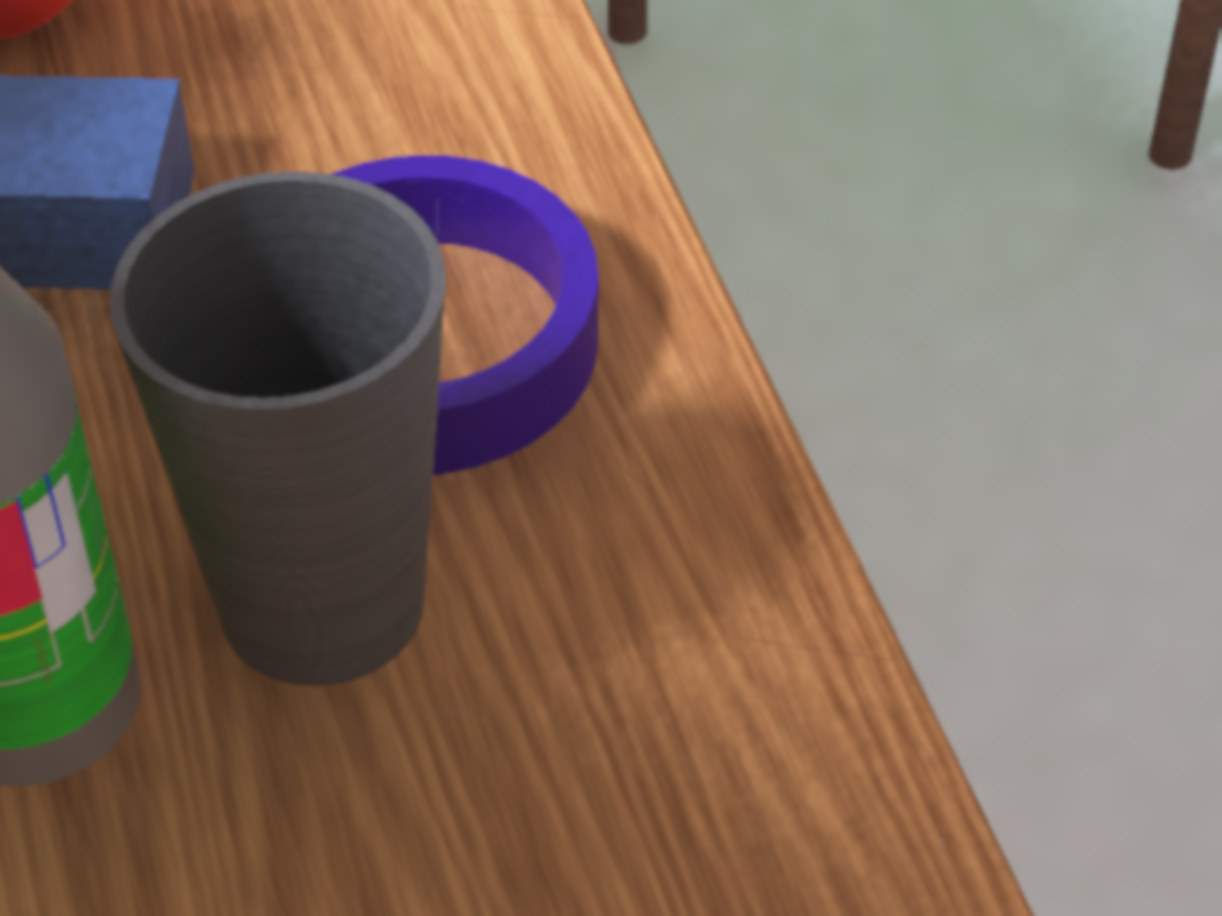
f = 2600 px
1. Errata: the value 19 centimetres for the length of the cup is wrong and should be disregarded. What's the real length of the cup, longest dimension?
Along its longest axis, the cup measures 11.8 centimetres.
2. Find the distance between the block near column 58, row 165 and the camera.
The range from the camera to the block near column 58, row 165 is 69.2 centimetres.
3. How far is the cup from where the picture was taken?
In camera coordinates, the cup has a depth of 54.4 centimetres.
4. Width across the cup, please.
Edge to edge, the cup spans 6.2 centimetres.
